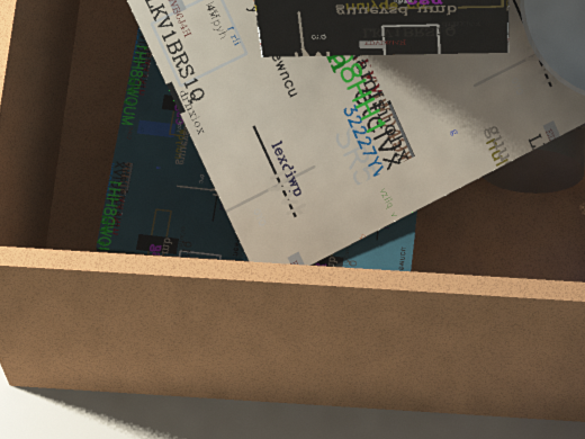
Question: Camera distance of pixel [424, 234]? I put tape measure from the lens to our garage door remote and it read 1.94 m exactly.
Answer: 1.59 m

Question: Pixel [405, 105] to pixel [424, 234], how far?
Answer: 0.14 m

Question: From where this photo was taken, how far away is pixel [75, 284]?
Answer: 1.37 m

